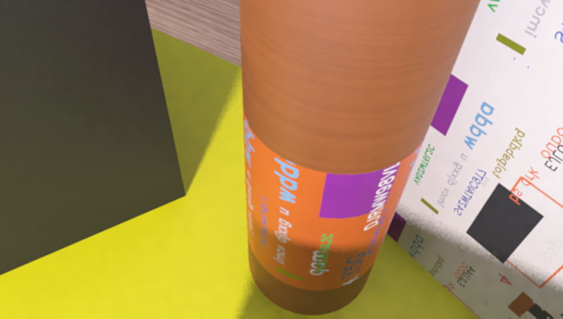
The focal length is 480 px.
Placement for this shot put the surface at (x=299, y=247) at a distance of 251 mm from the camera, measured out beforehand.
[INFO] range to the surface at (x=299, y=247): 251 mm
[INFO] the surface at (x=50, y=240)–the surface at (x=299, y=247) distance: 186 mm
